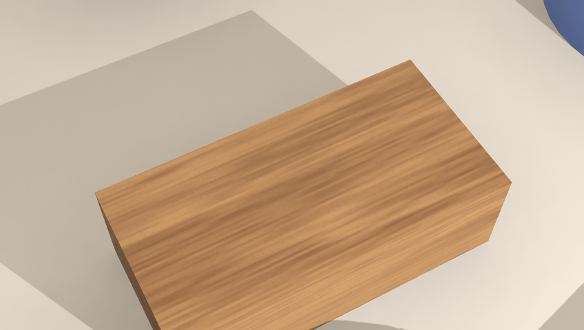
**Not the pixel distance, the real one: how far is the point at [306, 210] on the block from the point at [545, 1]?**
149 mm.

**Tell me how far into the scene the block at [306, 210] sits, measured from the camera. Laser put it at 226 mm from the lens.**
226 mm.

